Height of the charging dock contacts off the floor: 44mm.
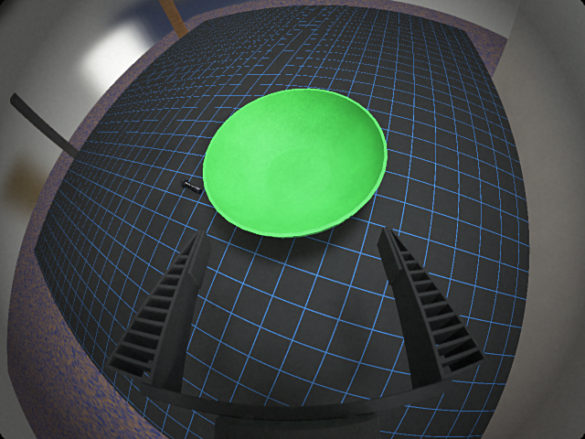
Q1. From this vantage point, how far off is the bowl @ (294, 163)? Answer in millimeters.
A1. 278 mm

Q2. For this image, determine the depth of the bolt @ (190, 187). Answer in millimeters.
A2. 289 mm

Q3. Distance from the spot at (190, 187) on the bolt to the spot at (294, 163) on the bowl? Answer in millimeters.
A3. 147 mm

